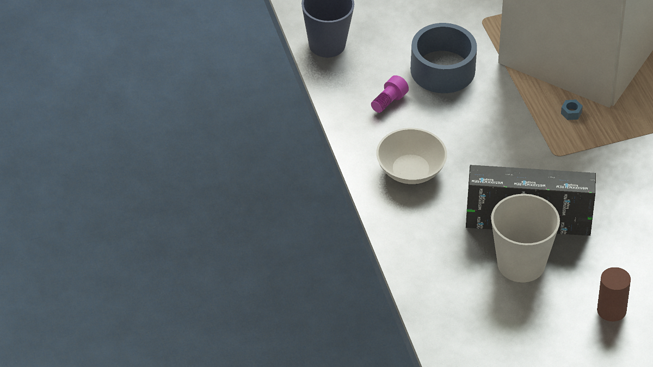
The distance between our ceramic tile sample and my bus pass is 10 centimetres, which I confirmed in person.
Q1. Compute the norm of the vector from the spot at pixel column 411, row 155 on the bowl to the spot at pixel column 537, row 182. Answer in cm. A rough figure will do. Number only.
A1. 22

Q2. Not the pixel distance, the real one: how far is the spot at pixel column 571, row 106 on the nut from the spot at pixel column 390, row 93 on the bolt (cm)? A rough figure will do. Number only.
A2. 25

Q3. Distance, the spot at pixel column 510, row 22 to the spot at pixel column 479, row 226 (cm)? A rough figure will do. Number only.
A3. 32

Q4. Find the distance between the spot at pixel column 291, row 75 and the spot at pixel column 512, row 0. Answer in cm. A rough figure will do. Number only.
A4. 116

